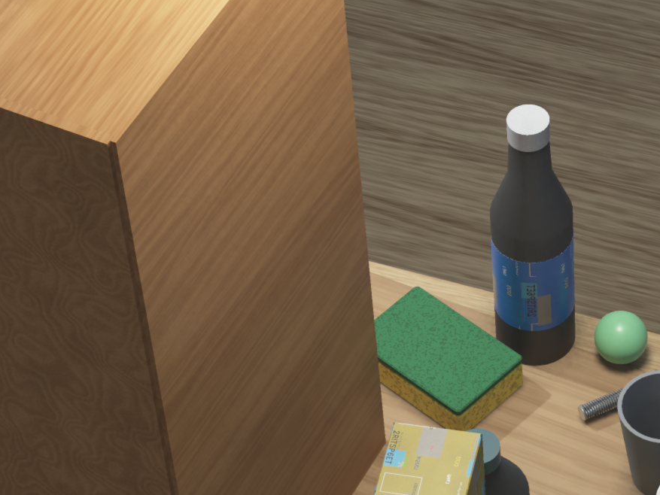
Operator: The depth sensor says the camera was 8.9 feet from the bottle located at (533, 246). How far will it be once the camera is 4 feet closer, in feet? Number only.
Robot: 4.9
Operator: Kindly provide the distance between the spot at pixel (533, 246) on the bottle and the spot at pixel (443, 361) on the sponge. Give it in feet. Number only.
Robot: 0.5
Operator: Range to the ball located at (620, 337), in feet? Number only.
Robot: 9.2
